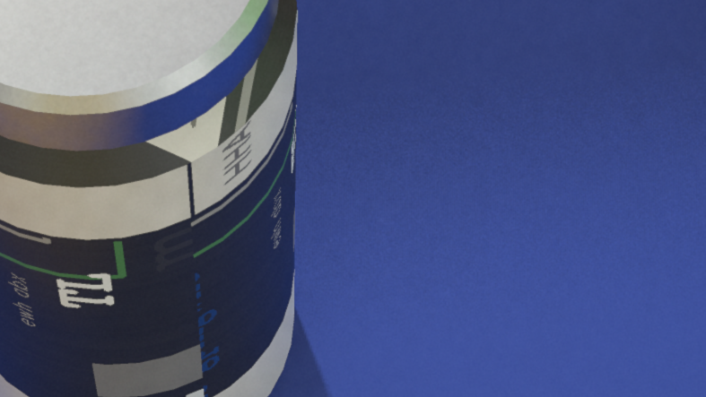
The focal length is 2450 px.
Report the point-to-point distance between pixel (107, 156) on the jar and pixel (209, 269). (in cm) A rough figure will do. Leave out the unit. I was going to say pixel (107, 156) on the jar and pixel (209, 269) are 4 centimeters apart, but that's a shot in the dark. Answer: 5
